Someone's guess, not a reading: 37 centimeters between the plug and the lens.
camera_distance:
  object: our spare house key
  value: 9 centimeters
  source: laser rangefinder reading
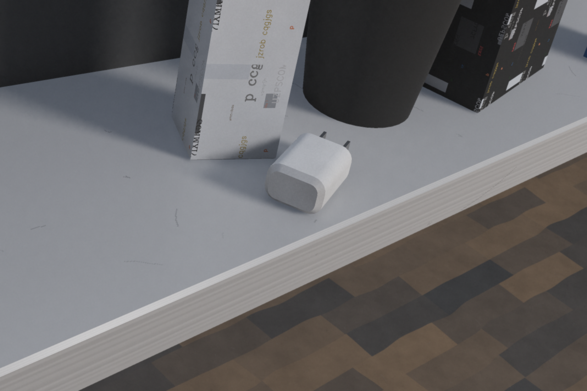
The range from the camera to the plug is 48 centimeters.
